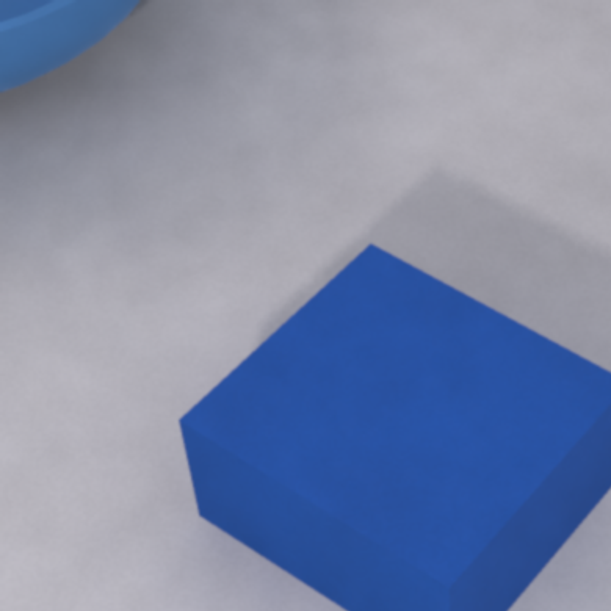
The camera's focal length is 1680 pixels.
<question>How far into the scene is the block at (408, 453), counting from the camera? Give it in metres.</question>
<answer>about 0.297 meters</answer>
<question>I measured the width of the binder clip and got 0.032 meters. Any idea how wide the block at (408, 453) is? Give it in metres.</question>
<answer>about 0.068 meters</answer>
